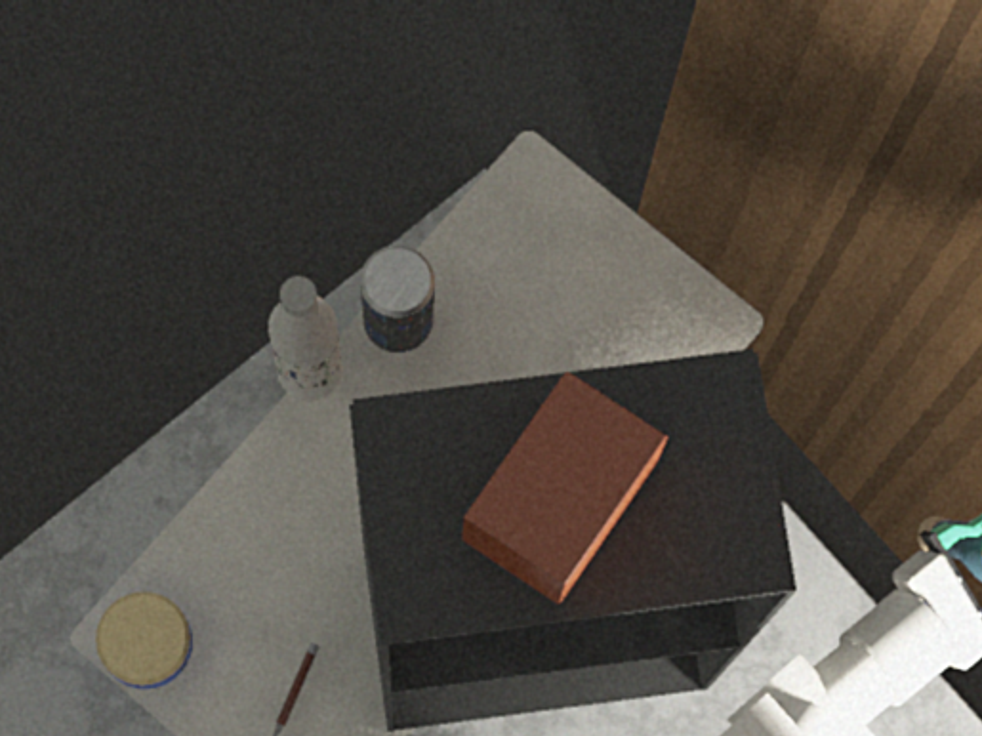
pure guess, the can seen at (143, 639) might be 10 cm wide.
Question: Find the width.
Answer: 9 cm

